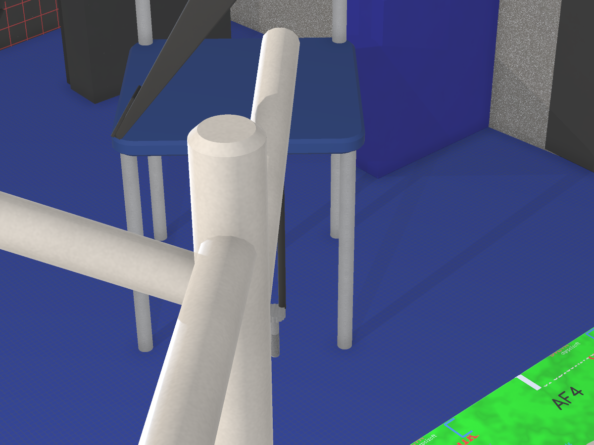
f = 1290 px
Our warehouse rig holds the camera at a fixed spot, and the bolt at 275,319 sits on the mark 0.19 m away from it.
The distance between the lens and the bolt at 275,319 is 0.19 m.
